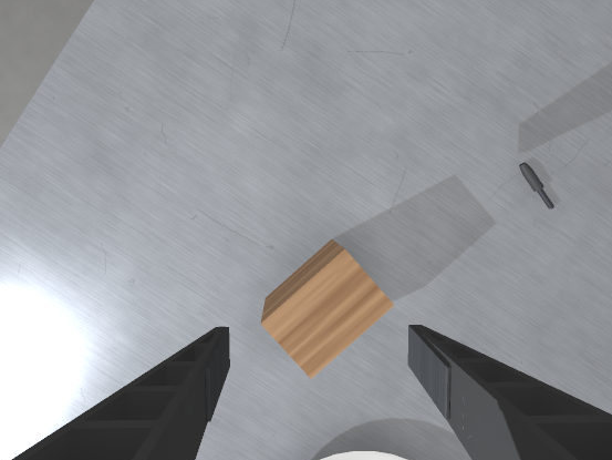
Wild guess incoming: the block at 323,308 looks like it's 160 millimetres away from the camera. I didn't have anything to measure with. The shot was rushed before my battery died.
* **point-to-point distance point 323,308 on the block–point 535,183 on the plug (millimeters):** 189
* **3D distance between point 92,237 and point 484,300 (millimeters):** 302
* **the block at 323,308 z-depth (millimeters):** 218
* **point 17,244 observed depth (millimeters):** 260
